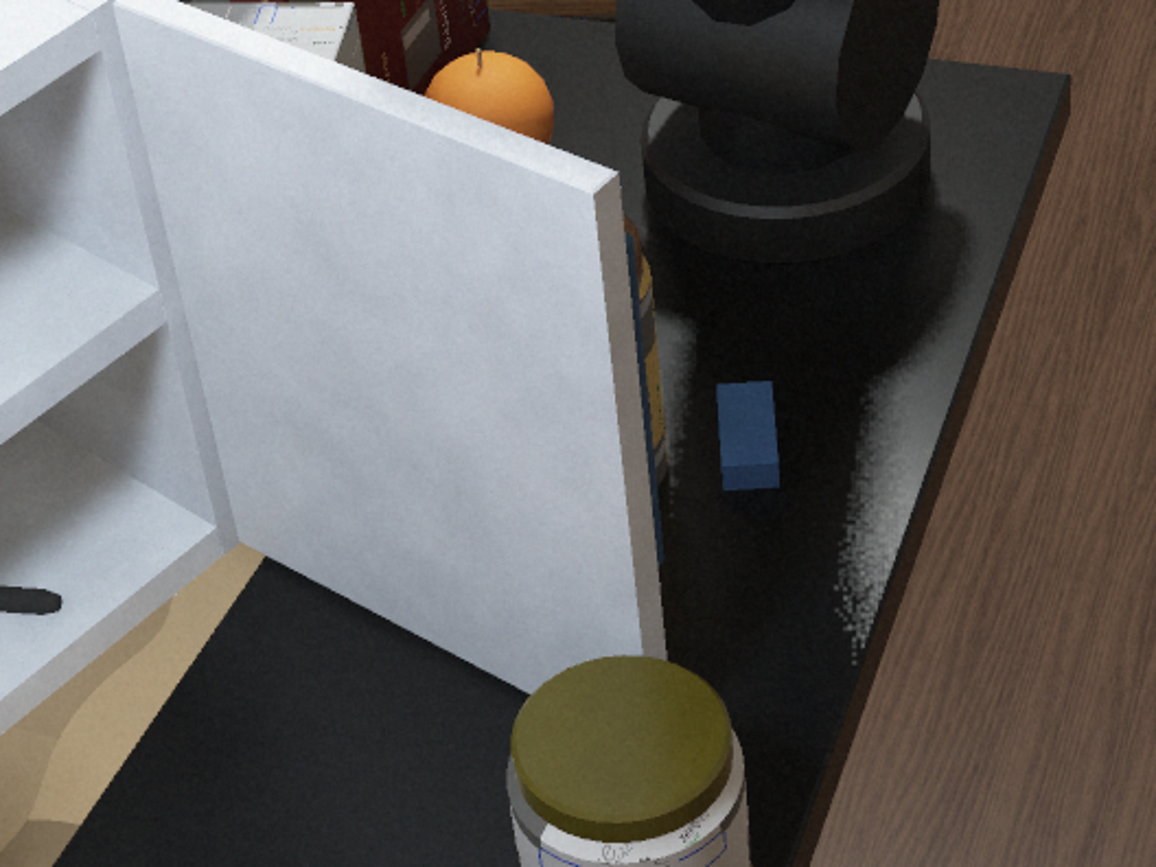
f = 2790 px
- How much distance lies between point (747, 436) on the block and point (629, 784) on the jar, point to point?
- 28.3 centimeters
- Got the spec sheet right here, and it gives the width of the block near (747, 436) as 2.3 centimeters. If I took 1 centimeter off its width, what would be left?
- 1.3 centimeters
